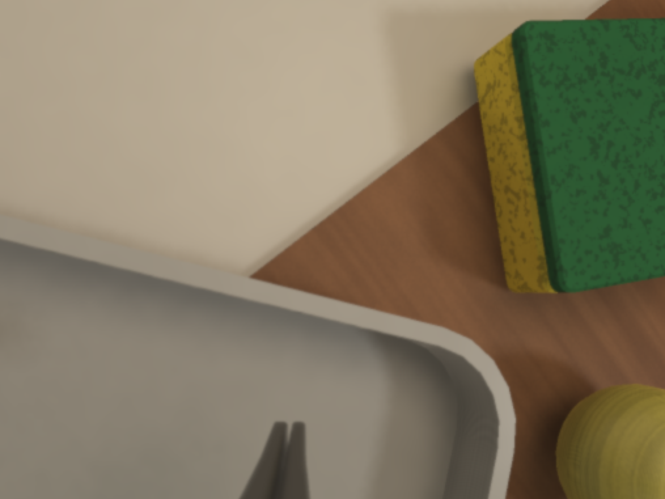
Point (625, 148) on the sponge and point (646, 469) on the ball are 3.2 inches apart.
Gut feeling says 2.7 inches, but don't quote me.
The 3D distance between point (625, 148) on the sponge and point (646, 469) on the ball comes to 3.2 inches.
